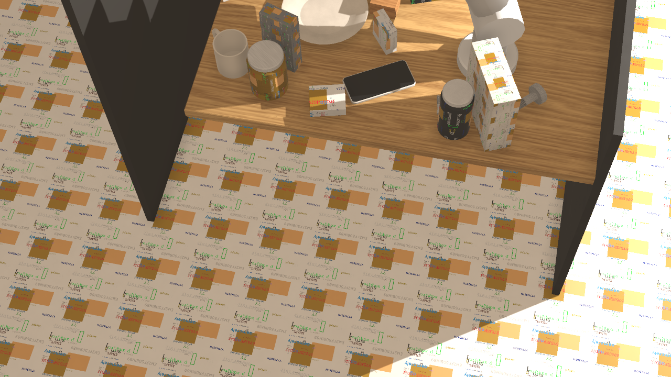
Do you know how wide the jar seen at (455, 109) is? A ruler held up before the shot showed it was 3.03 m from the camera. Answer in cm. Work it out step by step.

Depth = 303.0 cm (given)
Edge pixels: (439, 107), (471, 111)
Size in pixels = √((471 − 439)² + (111 − 107)²) = 32 px
Focal length ≈ 1060 px
Actual size = depth × size in pixels / focal length = 303.0 × 32 / 1060 = 9.1 cm
